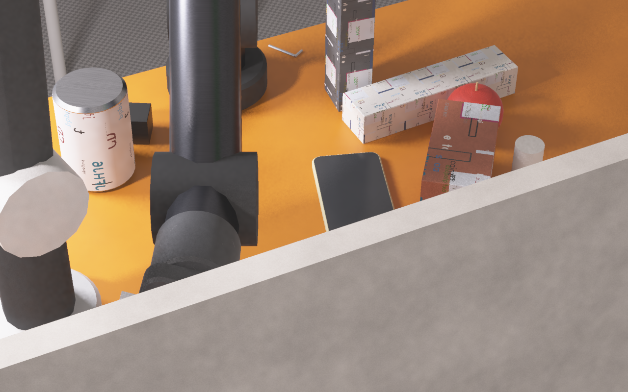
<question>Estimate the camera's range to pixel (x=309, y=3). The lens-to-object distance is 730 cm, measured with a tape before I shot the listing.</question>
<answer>730 cm.</answer>
